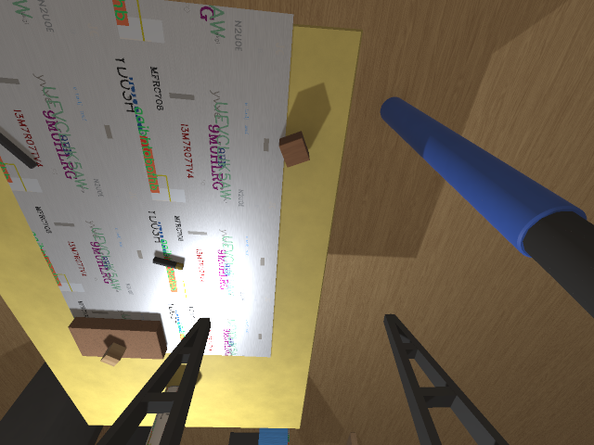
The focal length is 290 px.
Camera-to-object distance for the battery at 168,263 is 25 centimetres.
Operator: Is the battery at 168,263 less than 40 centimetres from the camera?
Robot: yes
